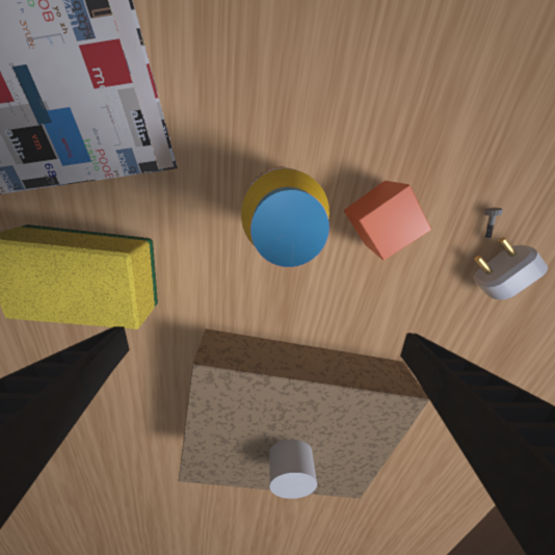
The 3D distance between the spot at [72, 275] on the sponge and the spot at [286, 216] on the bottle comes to 14.8 centimeters.
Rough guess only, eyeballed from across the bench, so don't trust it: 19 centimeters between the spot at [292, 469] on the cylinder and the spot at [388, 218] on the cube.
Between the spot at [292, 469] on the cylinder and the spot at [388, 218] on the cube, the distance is 20.2 centimeters.
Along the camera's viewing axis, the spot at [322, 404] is 20.2 centimeters out.
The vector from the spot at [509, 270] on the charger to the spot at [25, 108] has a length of 30.9 centimeters.
